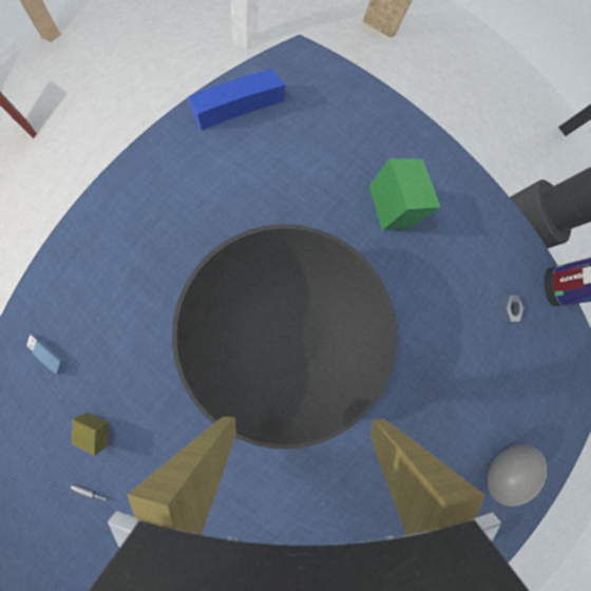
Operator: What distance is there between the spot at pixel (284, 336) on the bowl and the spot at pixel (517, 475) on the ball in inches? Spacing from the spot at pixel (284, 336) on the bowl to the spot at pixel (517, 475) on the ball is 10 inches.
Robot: 10 inches
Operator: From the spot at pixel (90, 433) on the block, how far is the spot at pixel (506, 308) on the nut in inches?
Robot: 14.8 inches
